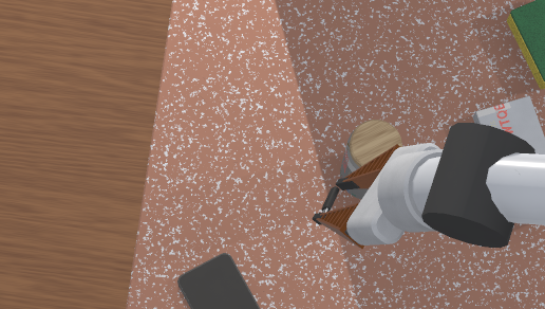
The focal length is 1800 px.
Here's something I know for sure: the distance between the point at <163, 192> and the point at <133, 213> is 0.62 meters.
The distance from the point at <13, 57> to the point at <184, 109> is 0.71 meters.
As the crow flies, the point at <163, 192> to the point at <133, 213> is 0.62 meters.
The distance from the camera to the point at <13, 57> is 2.73 meters.
